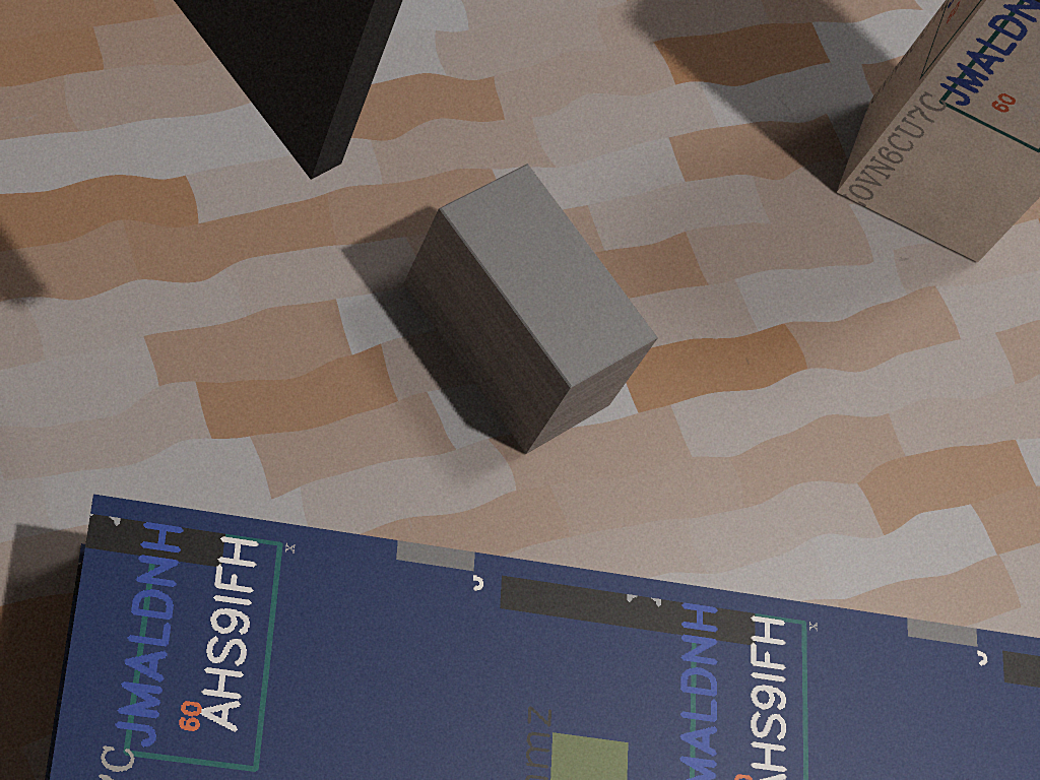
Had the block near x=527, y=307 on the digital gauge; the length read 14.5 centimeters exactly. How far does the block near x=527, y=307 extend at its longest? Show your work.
Physical span ≈ 14.5 cm (given)
There's nothing to calculate: the length is 14.5 cm.
